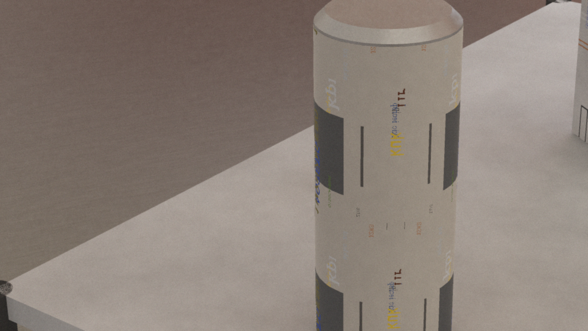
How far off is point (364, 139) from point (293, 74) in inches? 73.4 in
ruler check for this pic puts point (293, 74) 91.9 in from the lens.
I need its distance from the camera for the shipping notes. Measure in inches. 91.9 in
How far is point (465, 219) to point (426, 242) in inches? 5.4 in
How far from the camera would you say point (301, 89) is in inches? 89.3 in
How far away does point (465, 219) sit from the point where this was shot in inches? 24.7 in
